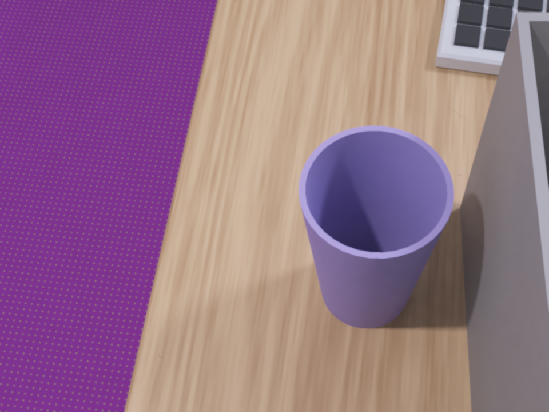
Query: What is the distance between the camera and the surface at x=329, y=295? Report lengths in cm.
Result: Around 46 centimeters.
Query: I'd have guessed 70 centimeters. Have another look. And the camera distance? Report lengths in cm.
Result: Around 46 centimeters.
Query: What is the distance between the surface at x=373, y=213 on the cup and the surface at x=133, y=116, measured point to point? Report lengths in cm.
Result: Around 108 centimeters.
